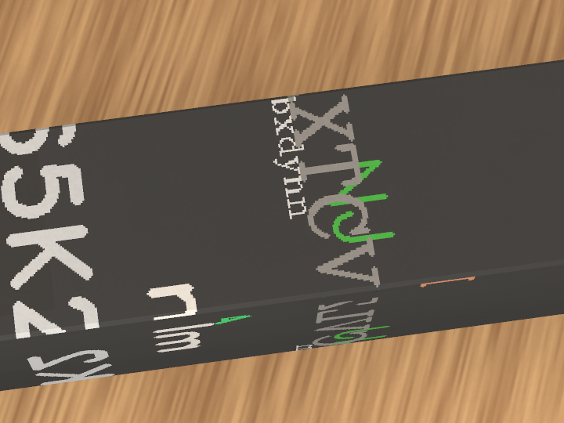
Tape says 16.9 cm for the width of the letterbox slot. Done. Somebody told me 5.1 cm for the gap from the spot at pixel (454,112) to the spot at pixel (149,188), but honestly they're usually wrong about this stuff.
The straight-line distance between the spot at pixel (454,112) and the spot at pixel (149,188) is 6.2 cm.
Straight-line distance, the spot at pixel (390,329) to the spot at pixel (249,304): 4.4 cm.
